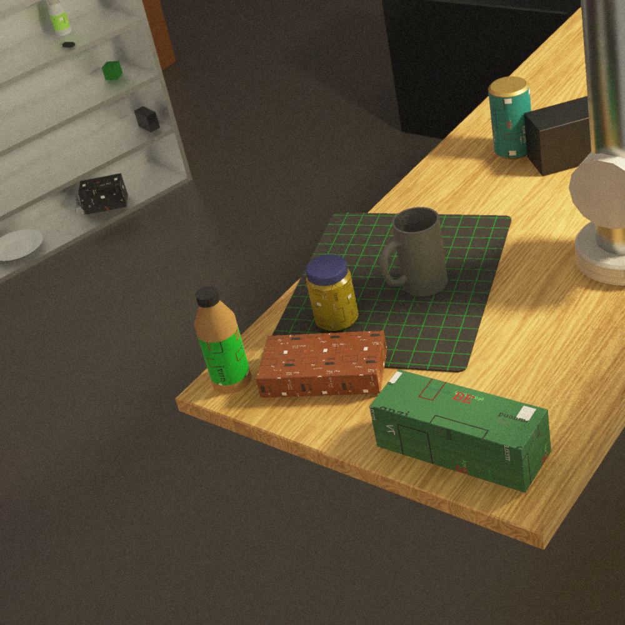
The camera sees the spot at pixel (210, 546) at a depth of 2.28 meters.
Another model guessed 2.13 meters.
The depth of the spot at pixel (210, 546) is 2.28 meters.
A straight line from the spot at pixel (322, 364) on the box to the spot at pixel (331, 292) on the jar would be 0.11 meters long.
